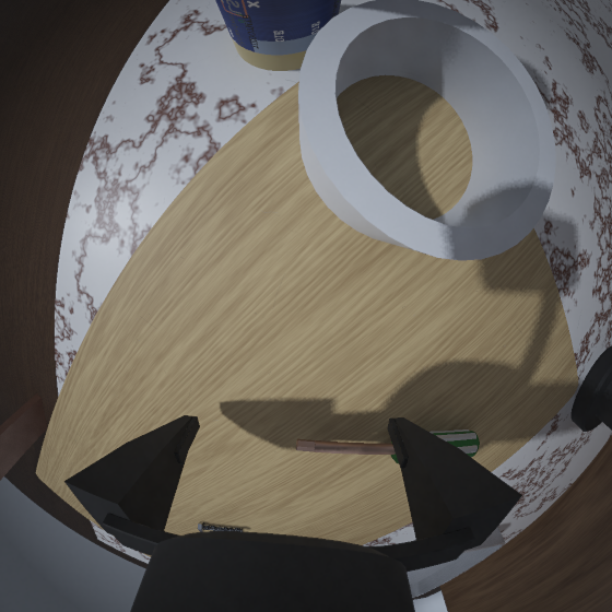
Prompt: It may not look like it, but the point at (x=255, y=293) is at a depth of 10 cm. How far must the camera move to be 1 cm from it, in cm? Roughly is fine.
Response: 9 cm.

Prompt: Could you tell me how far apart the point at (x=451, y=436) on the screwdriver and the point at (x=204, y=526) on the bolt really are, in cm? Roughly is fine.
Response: 18 cm.

